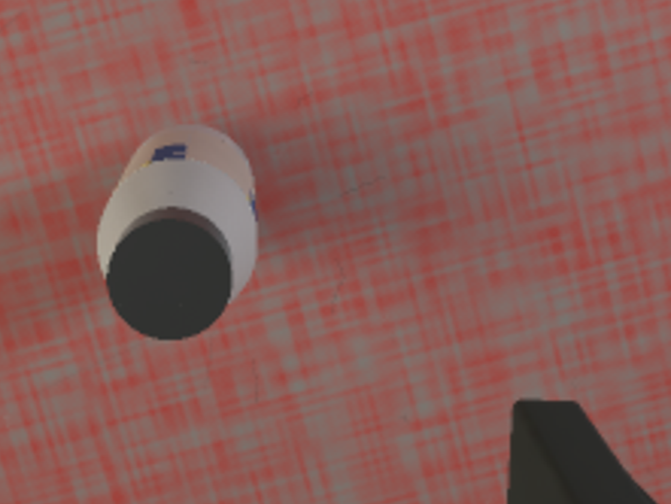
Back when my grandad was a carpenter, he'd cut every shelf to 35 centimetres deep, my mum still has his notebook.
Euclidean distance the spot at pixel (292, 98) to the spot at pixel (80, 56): 7 centimetres.
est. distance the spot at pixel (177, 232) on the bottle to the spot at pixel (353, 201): 12 centimetres.
